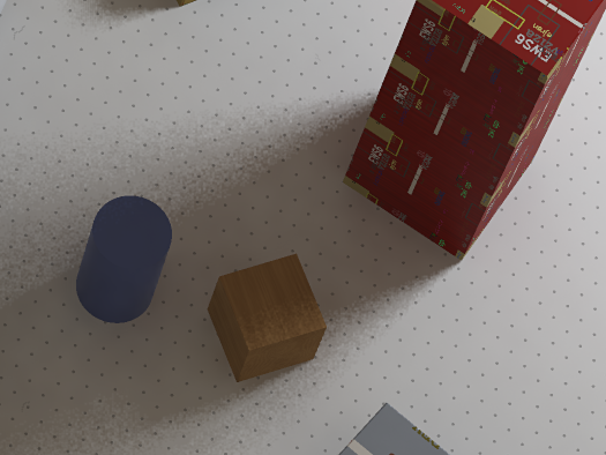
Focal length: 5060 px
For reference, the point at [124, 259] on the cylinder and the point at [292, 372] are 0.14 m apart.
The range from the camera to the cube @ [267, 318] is 2.94 m.
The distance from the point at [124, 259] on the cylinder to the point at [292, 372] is 0.14 m.
